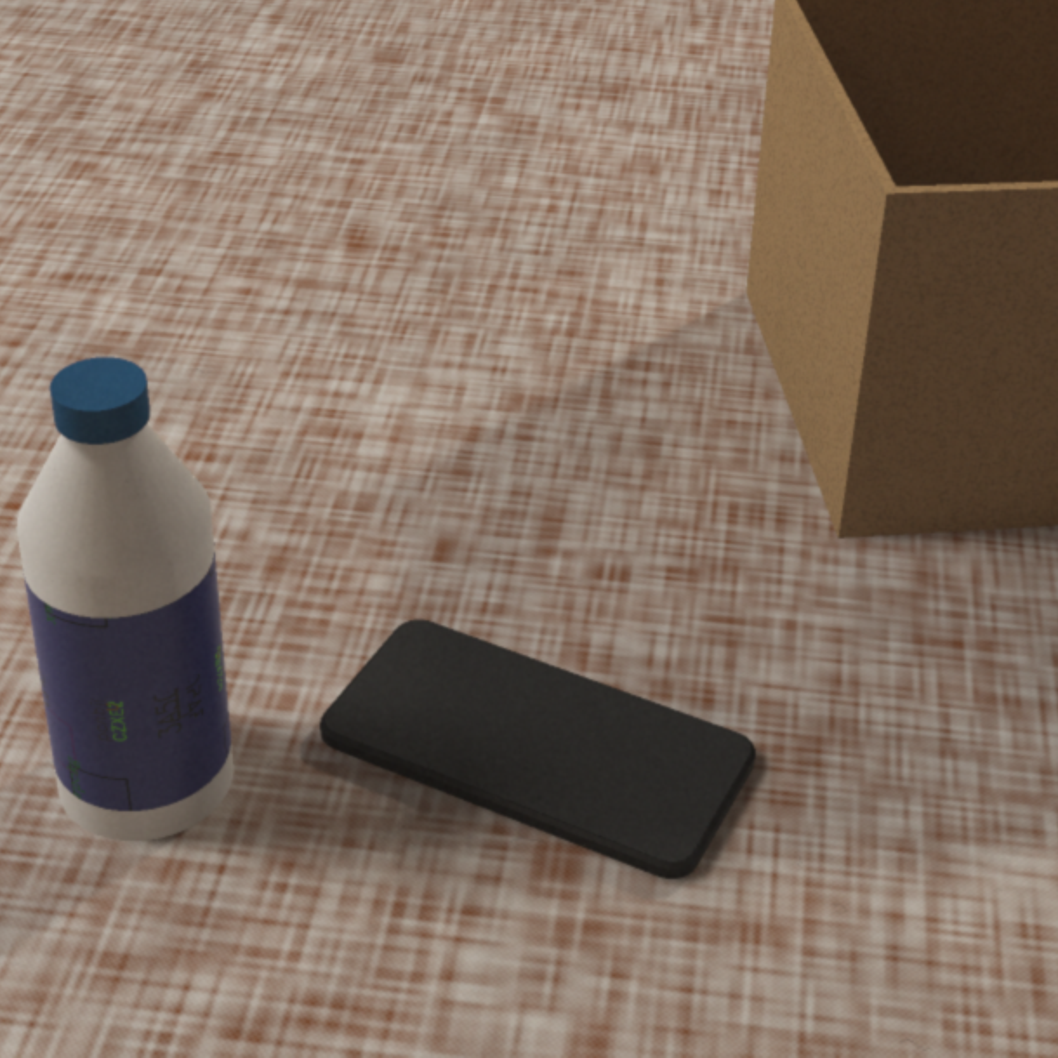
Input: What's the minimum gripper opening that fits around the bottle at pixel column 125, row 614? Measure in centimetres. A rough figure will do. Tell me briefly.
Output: Close to 6 cm.
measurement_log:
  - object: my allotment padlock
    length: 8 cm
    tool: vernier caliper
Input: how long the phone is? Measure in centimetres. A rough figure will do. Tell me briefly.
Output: around 15 cm
